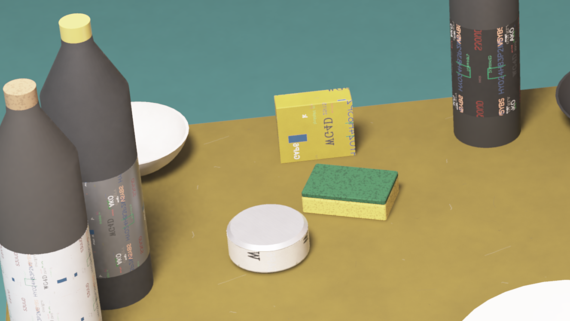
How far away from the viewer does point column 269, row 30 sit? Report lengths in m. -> 3.96 m
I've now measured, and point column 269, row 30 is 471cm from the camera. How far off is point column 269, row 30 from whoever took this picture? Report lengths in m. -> 4.71 m
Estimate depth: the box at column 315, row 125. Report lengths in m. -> 2.87 m
